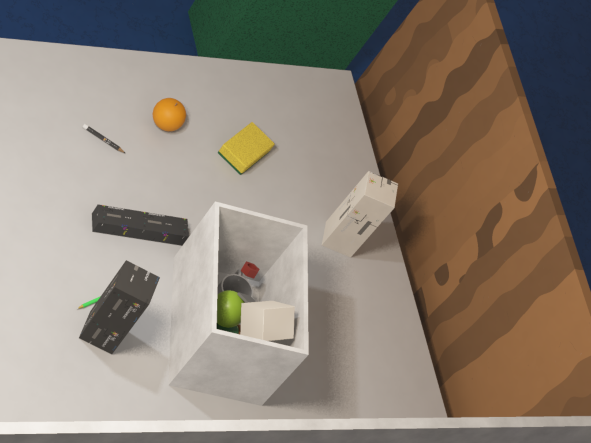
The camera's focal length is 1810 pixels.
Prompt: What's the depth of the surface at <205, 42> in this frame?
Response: ~5.01 m

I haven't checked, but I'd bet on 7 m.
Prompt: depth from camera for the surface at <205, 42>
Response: ~5.01 m

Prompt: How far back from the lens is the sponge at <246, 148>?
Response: ~3.91 m

